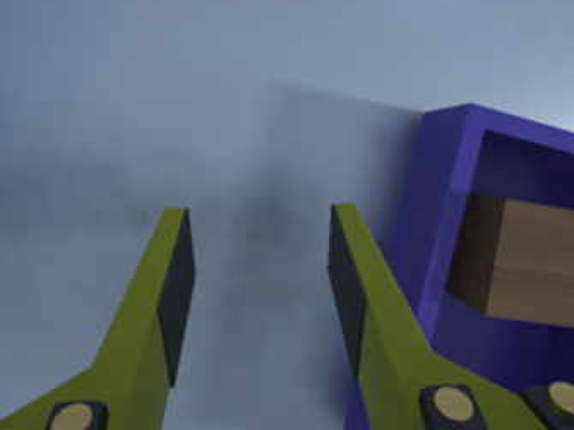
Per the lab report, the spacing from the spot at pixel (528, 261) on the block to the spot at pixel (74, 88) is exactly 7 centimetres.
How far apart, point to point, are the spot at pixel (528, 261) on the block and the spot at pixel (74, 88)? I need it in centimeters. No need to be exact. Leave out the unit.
7
